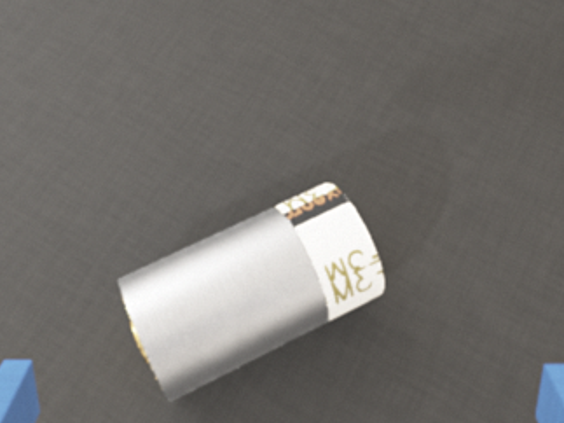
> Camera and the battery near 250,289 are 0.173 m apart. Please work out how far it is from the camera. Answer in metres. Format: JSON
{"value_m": 0.173}
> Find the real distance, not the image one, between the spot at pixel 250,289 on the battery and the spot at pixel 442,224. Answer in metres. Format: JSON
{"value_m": 0.072}
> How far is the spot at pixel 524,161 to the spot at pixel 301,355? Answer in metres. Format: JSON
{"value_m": 0.093}
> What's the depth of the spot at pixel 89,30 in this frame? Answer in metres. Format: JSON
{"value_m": 0.236}
